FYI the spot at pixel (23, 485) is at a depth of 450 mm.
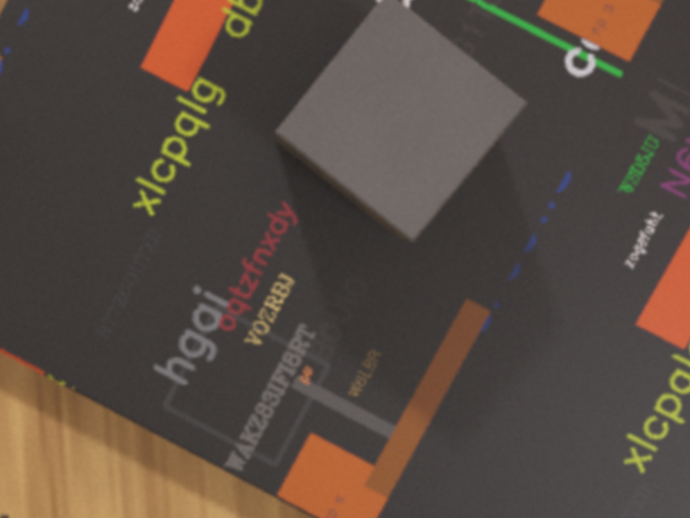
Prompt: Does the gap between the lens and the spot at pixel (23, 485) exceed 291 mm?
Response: Yep.

